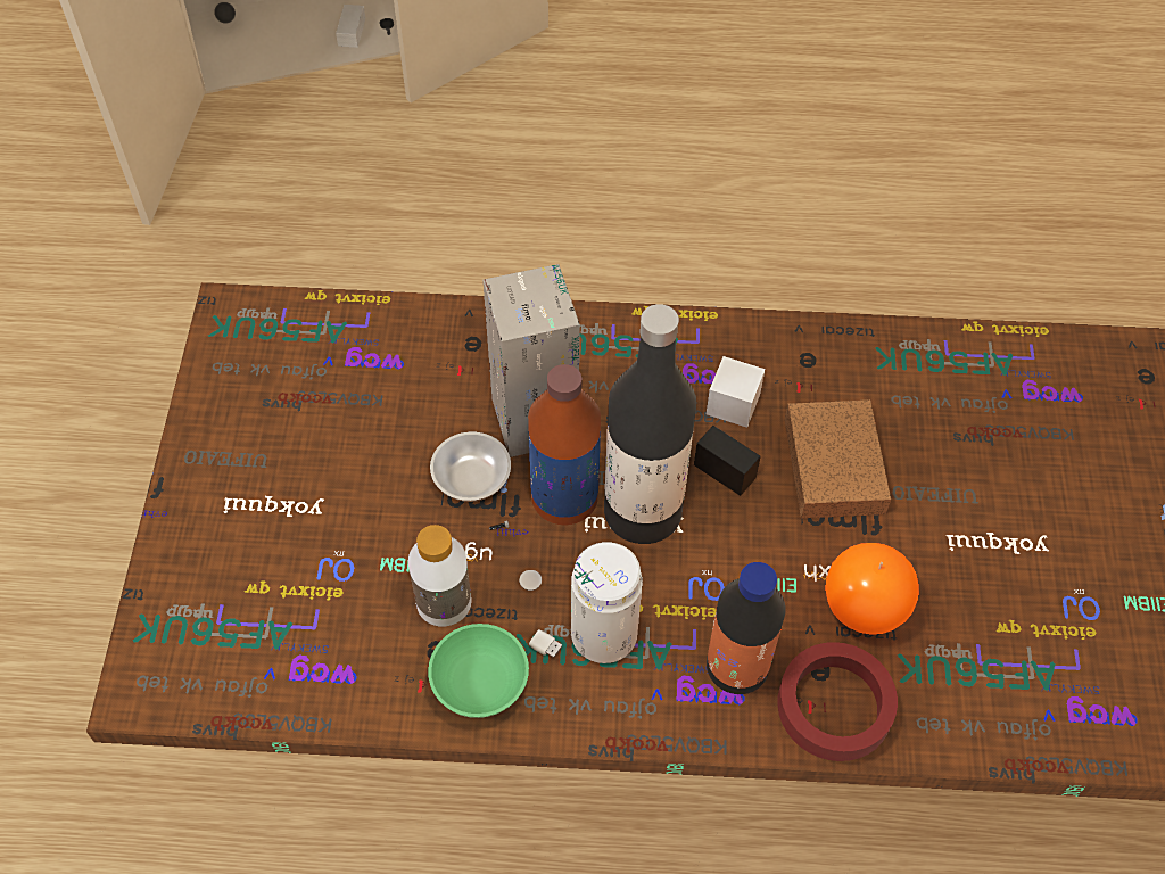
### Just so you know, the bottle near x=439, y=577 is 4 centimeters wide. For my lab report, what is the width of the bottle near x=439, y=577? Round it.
4 centimeters

